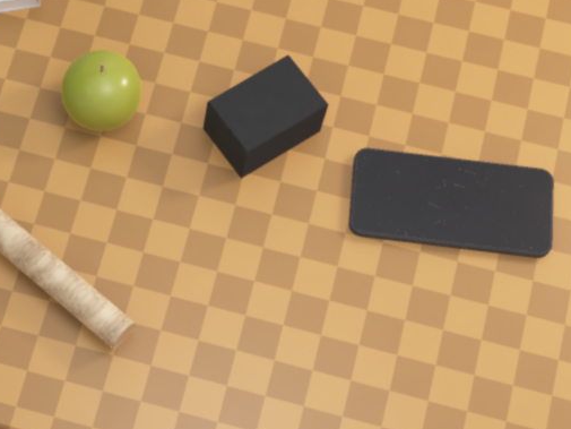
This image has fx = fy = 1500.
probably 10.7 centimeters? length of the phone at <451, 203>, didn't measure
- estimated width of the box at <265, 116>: 8.4 centimeters
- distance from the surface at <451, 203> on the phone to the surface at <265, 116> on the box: 15.7 centimeters
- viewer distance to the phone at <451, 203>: 113 centimeters
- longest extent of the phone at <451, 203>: 15.1 centimeters
